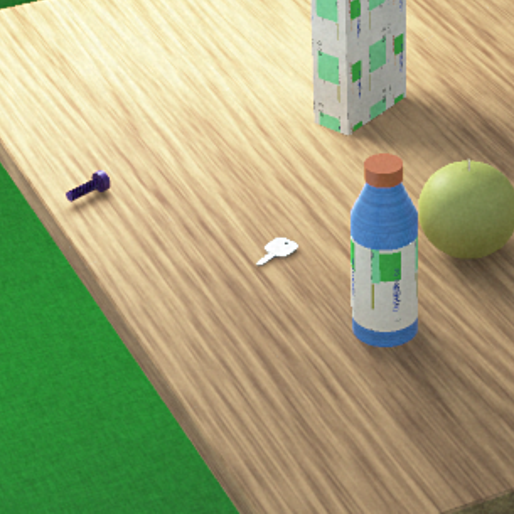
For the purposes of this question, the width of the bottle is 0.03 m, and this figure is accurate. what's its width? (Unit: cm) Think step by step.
Actual size = 3.0 cm (as stated)
So the width is 3.0 cm.
